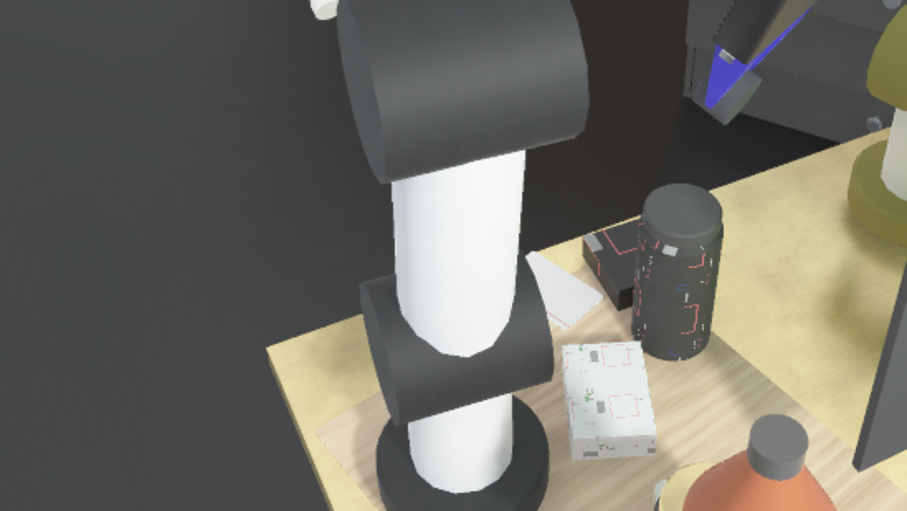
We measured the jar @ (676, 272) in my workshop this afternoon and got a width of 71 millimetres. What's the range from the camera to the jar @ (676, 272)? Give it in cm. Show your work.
Physical span = 7.1 cm (as stated)
Edge pixels: (637, 269), (717, 275)
Span in pixels = √((717 - 637)² + (275 - 269)²) = 80 px
Focal length ≈ 1270 px
Distance from the camera = focal length × physical span / span in pixels = 1270 × 7.1 / 80 = 112.7 cm
